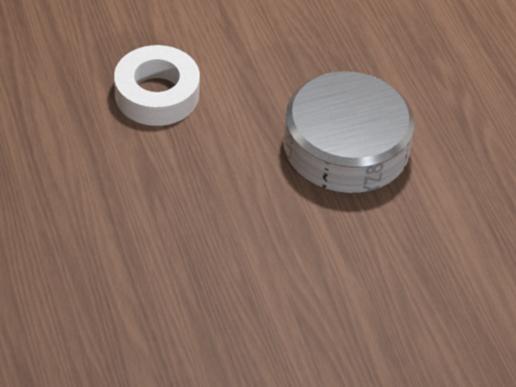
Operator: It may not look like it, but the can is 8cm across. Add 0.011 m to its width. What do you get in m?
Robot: 0.091 m.
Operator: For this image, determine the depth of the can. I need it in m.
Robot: 0.908 m.
